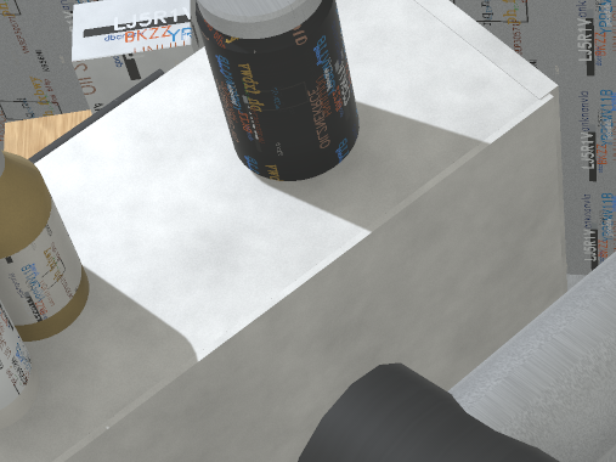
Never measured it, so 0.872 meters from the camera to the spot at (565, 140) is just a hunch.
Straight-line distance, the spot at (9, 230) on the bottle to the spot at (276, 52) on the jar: 0.145 meters.
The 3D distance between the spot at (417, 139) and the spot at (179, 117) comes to 0.128 meters.
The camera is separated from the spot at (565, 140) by 1.687 meters.
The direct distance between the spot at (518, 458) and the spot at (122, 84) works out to 0.892 meters.
